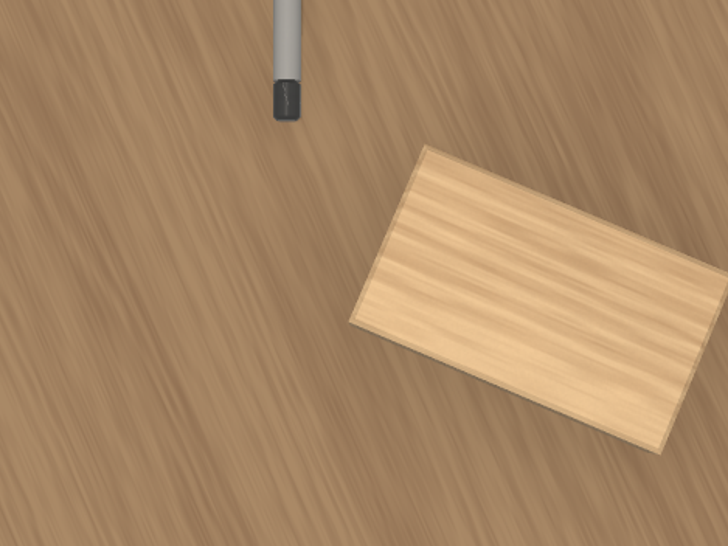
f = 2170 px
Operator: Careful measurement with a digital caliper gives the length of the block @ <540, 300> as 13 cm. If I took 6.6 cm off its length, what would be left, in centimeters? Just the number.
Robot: 6.4
